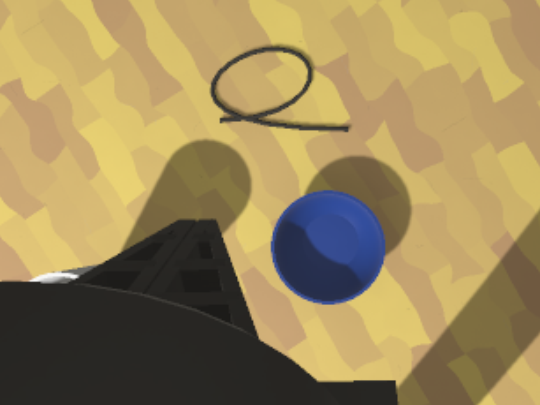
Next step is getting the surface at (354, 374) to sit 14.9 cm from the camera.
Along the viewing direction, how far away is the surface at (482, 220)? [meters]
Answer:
The range from the camera to the surface at (482, 220) is 0.419 m.
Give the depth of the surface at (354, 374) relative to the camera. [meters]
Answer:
The surface at (354, 374) is at a depth of 0.455 m.
